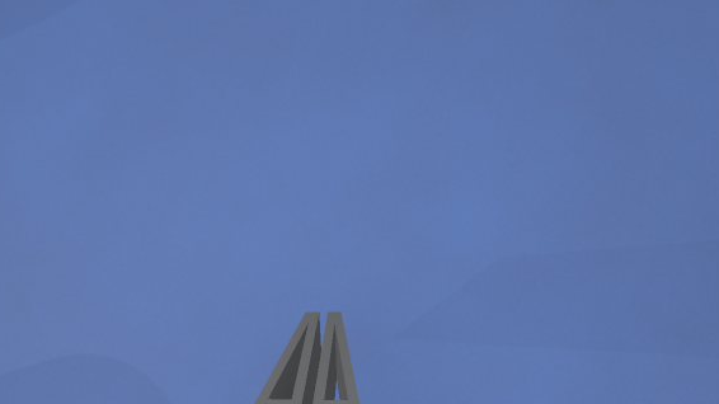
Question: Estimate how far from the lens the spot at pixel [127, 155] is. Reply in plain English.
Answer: Somewhere near 0.123 m.

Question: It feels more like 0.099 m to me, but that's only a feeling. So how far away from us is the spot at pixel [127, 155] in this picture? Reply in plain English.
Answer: About 0.123 m from the camera.

